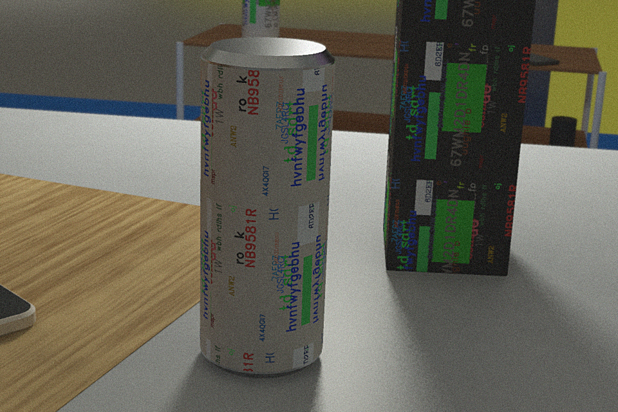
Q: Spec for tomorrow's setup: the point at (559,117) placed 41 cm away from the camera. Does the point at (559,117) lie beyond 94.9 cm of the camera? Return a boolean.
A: true
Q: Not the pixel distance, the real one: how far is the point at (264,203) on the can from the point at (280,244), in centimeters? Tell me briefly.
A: approx 1.8 cm
